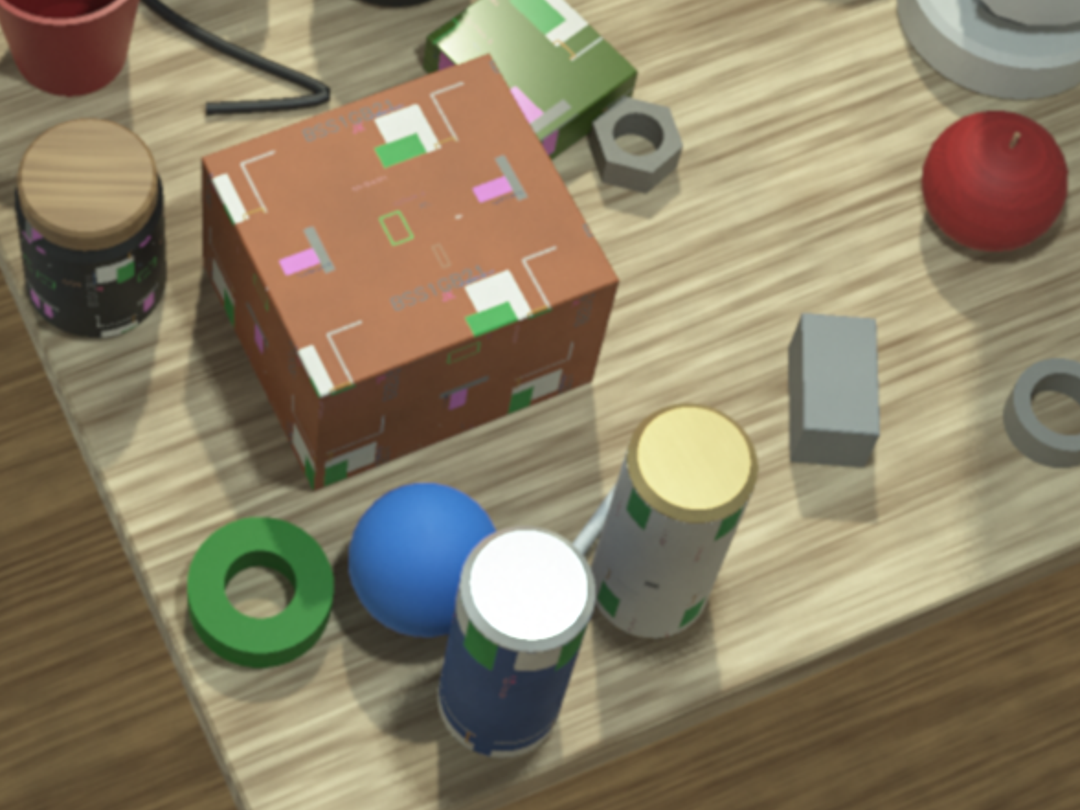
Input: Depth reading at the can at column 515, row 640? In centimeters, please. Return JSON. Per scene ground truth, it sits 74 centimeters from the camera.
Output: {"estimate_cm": 74}
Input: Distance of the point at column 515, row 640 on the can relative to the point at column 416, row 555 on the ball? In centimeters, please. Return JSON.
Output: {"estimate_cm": 7.2}
